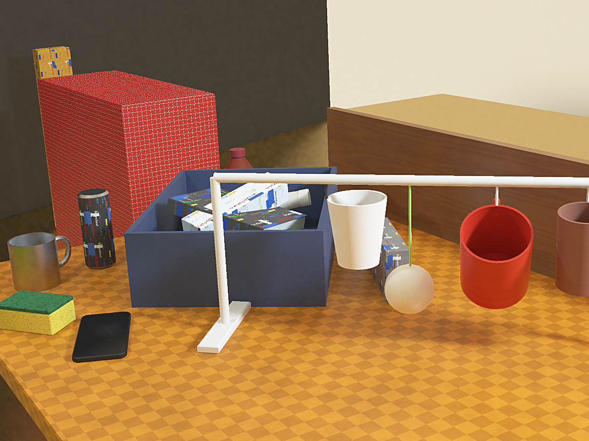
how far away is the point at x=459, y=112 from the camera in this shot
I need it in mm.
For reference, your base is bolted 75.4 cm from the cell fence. It's about 6729 mm away.
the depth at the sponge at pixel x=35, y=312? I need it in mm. It's 1280 mm away.
